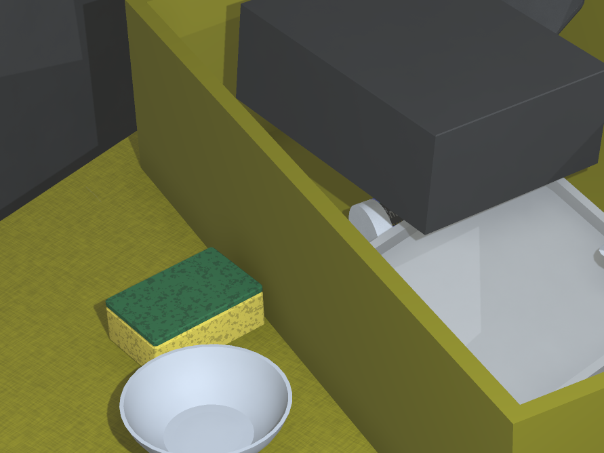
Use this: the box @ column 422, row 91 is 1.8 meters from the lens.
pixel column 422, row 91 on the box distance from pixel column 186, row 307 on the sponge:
0.25 meters.
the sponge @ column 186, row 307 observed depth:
1.83 meters.
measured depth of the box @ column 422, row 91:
1.8 meters.
